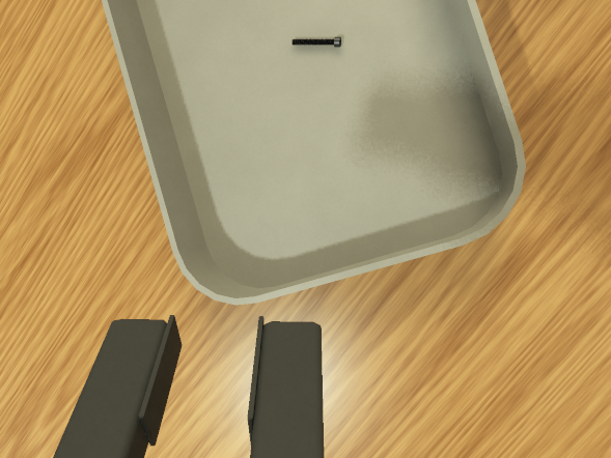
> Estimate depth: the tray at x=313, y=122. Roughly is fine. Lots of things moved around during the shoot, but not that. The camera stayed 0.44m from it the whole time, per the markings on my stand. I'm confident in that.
0.44m.
